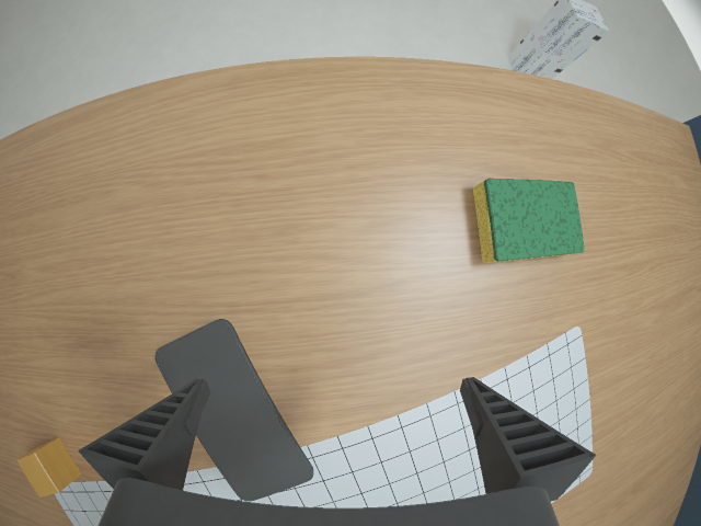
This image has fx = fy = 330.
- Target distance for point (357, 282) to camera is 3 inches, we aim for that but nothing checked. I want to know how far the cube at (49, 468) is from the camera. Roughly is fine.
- The distance between the lens and the cube at (49, 468) is 7 inches.
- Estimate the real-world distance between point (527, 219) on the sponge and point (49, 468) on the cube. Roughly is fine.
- The segment joining point (527, 219) on the sponge and point (49, 468) on the cube has a length of 20 inches.
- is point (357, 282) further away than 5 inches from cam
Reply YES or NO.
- YES.
